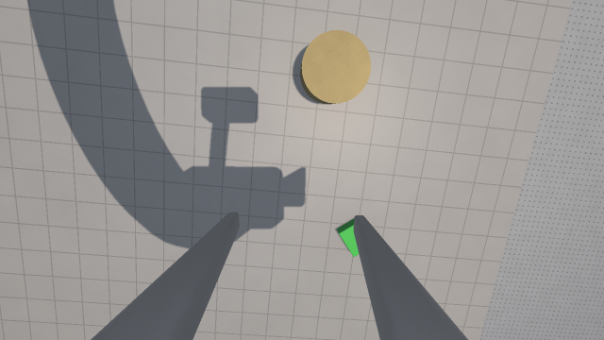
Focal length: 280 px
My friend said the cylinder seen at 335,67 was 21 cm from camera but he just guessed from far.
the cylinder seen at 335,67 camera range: 23.1 cm
